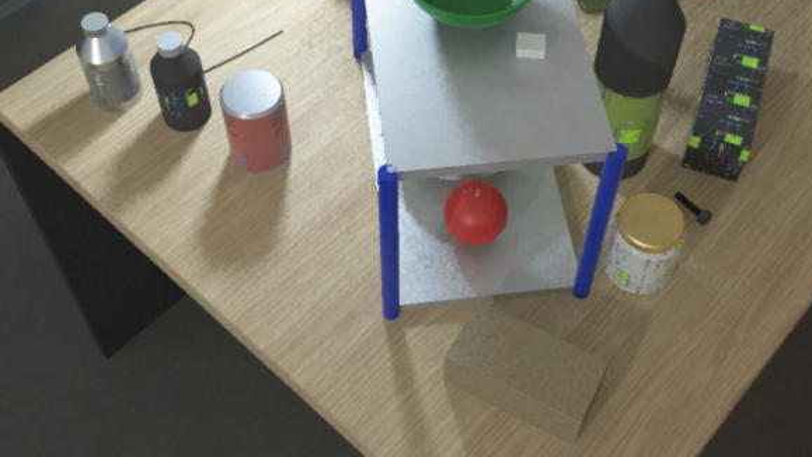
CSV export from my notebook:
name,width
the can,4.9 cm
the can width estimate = 4.9 cm
